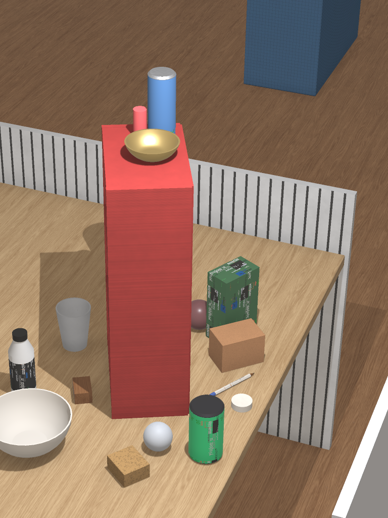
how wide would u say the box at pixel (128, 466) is 0.07 metres.
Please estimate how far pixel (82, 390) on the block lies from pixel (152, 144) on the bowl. 0.53 metres.
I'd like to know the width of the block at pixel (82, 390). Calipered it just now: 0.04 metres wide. 0.04 metres.
